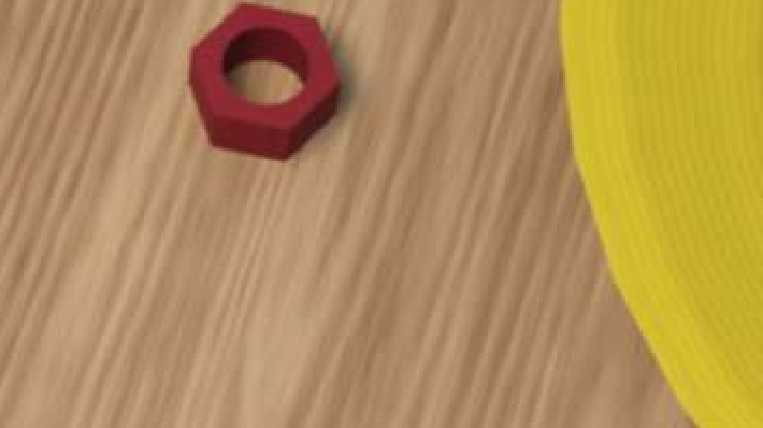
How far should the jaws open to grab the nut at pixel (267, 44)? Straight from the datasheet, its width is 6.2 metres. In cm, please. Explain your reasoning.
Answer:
6.2 metres can't be right, so I'll go by the picture.
Depth ≈ 70.0 cm
Edges: (190, 67), (338, 96)
Span in pixels = √((338 − 190)² + (96 − 67)²) = 151 px
Focal length ≈ 4850 px
True span = depth × span in pixels ÷ focal length = 70.0 × 151 ÷ 4850 = 2.2 cm
